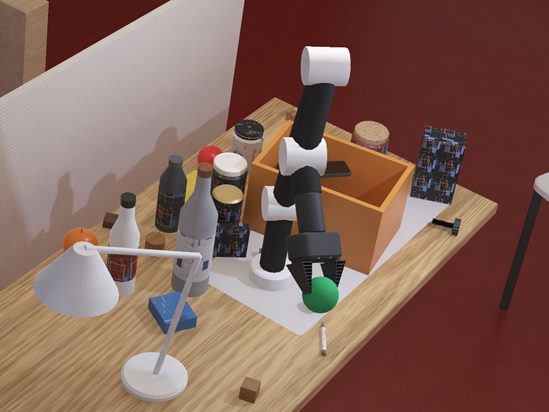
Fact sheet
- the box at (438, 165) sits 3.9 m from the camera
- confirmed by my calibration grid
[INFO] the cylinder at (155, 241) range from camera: 3.61 m
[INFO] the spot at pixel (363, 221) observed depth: 3.6 m
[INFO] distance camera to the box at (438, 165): 3.9 m
